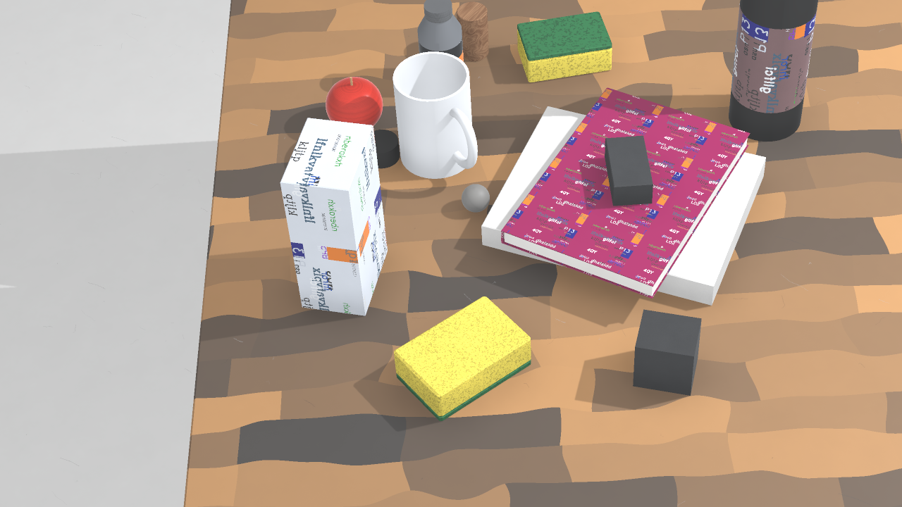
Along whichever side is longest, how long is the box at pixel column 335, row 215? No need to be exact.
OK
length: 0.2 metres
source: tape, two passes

0.2 metres

